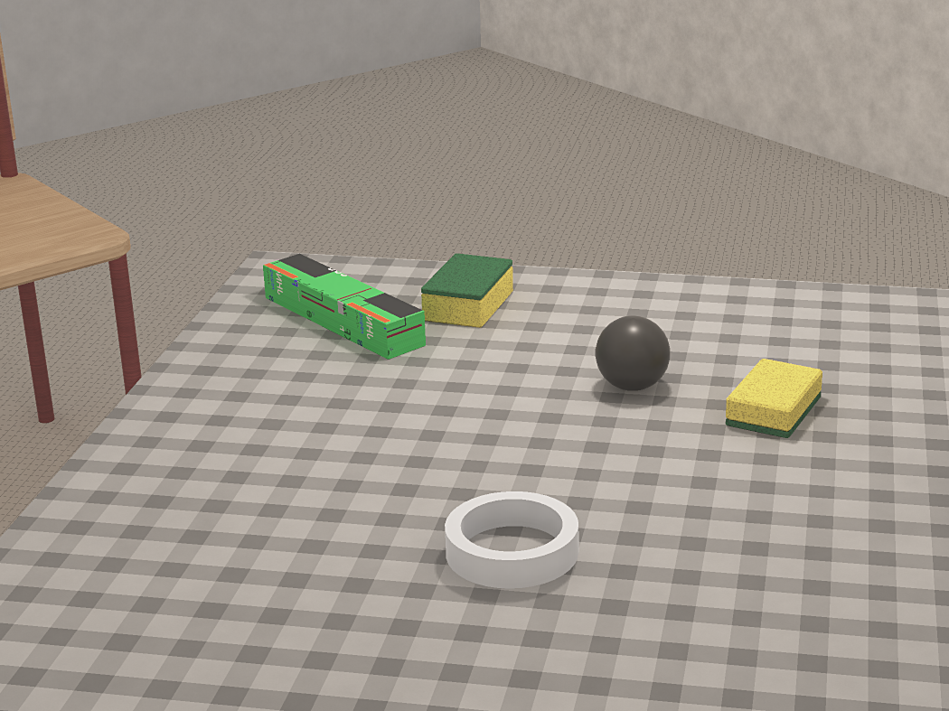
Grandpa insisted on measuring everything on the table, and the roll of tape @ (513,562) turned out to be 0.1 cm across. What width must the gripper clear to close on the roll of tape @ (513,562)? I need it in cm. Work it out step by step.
0.1 cm can't be right, so I'll go by the picture.
Distance ≈ 125.2 cm
Edges: (446, 540), (577, 540)
Size in the image = 577 - 446 = 131 px
Focal length ≈ 1710 px
Physical size = distance × size in the image / focal length = 125.2 × 131 / 1710 = 9.6 cm
